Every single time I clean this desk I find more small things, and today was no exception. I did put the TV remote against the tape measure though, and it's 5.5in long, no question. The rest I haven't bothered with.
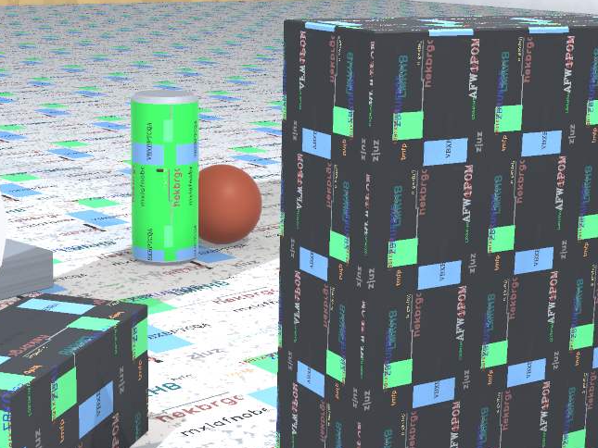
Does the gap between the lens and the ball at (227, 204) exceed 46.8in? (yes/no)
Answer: No.
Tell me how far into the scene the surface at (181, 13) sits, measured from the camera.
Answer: Depth: 160.1in.
